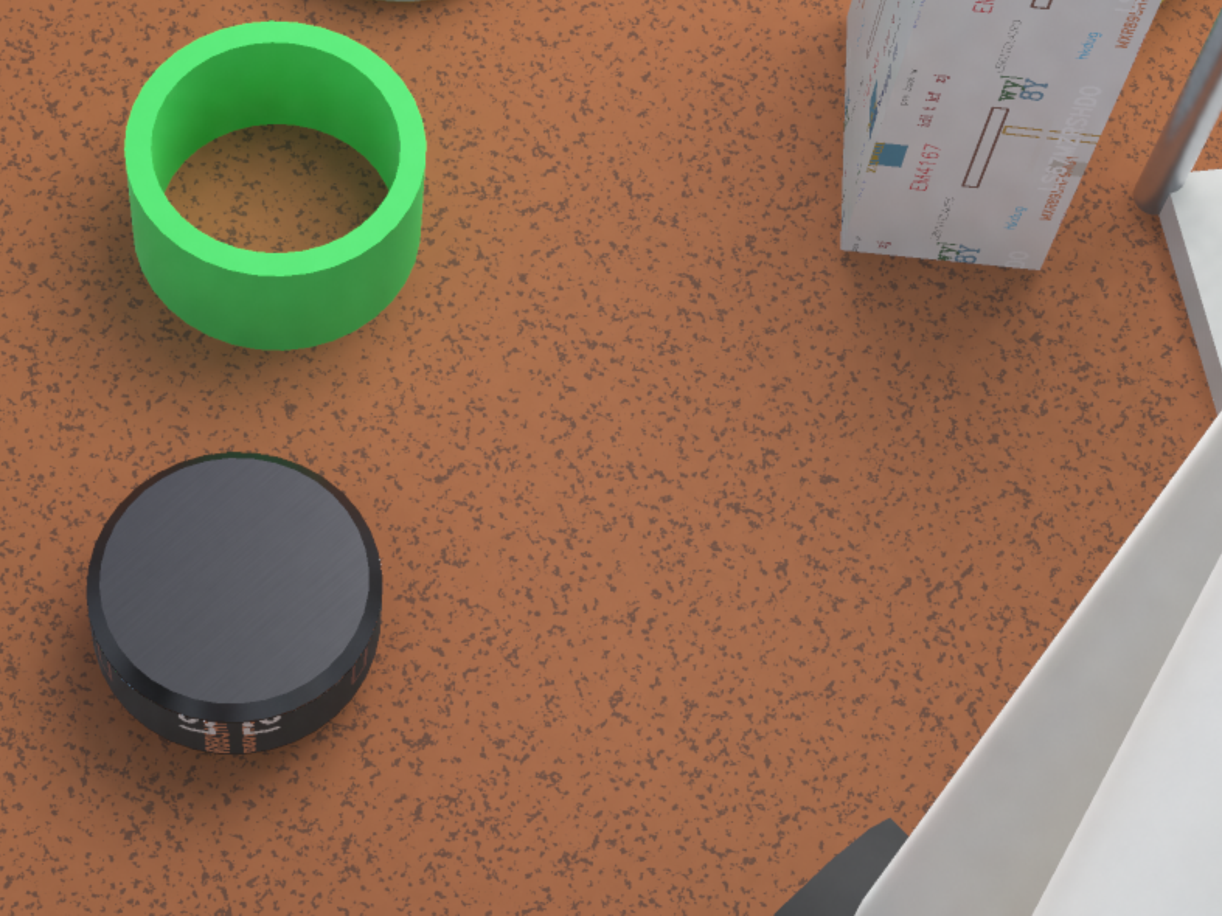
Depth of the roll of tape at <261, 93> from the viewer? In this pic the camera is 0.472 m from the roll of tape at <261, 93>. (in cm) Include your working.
Distance from the camera = 47.2 cm (your figure)
No estimate is needed, so the answer is 47.2 cm.
